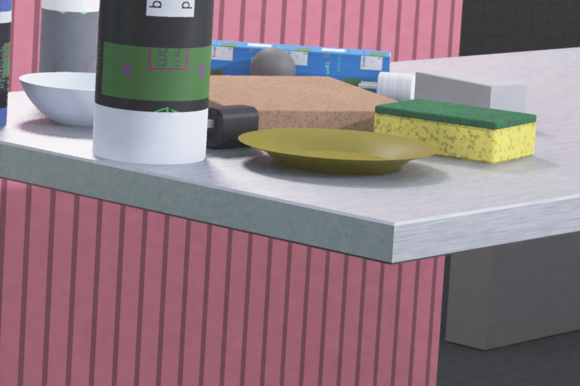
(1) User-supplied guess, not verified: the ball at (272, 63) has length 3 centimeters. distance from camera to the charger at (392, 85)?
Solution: 242 centimeters.
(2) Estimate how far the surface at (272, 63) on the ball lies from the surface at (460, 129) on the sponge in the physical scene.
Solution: 36 centimeters.
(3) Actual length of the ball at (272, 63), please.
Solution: 4 centimeters.
